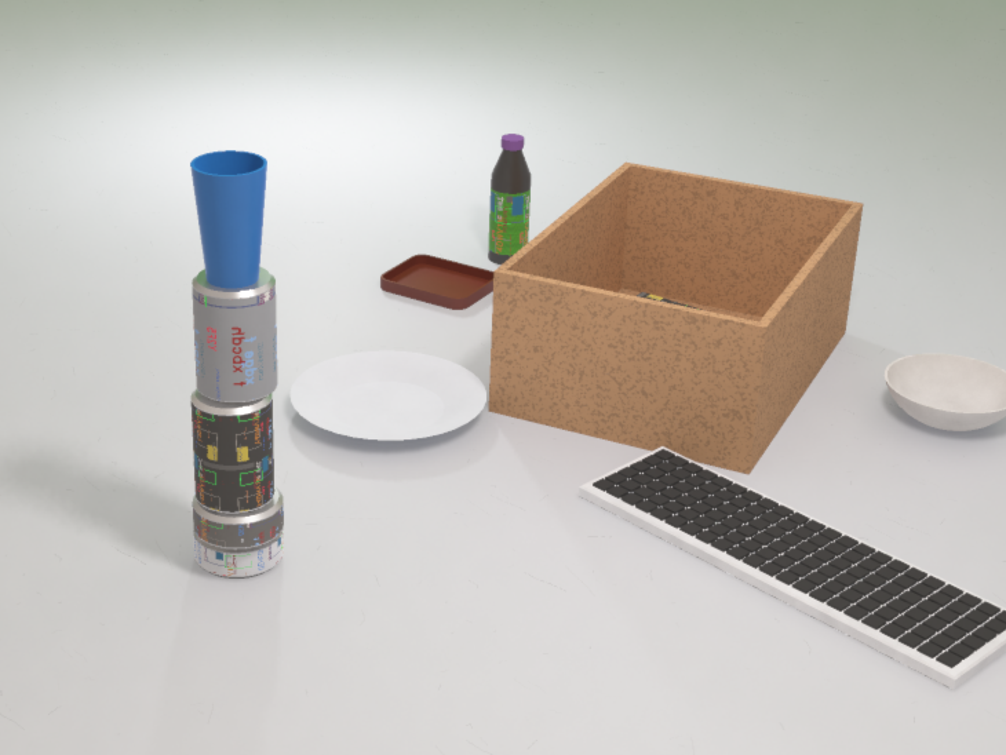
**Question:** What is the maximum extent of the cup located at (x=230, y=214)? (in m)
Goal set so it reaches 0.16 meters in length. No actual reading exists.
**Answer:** Probably 0.12 meters.

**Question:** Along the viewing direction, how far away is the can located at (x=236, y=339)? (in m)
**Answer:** Around 1.53 meters.

